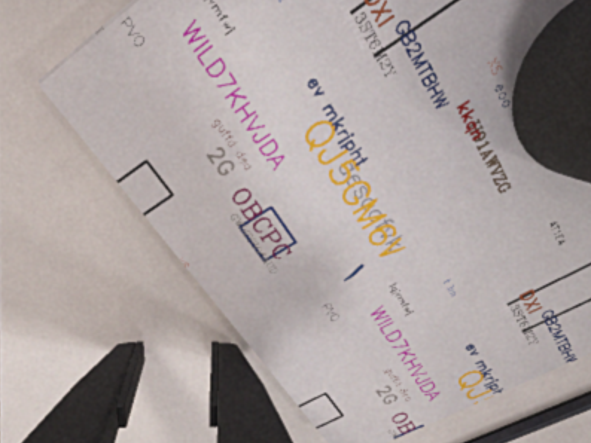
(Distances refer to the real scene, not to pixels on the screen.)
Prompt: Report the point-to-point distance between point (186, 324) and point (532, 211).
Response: 0.085 metres

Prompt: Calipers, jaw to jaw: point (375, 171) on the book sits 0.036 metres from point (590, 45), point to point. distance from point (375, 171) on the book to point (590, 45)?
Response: 0.036 metres

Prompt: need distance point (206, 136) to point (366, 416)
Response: 0.083 metres

